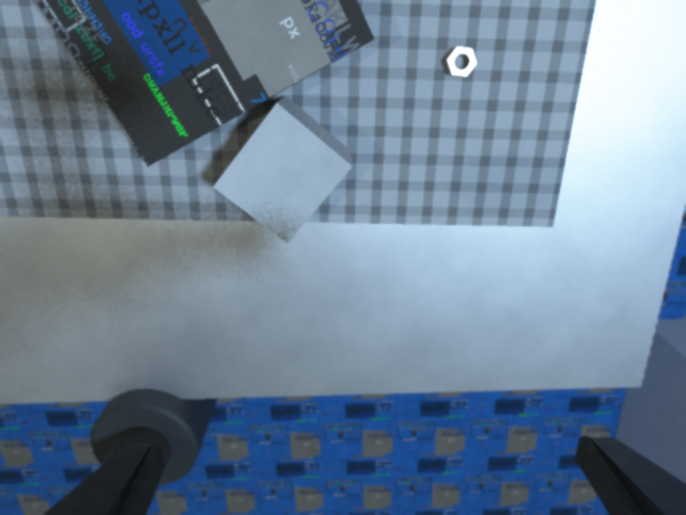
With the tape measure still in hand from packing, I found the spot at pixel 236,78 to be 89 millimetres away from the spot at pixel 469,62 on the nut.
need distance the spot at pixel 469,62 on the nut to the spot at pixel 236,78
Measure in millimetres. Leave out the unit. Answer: 89
